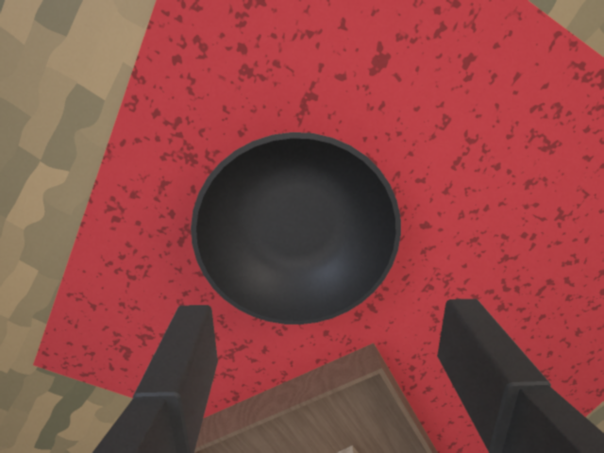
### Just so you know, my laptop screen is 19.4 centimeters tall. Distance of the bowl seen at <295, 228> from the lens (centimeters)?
About 22.8 centimeters

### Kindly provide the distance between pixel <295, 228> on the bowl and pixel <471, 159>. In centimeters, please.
About 11.5 centimeters

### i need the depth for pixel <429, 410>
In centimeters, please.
About 29.9 centimeters

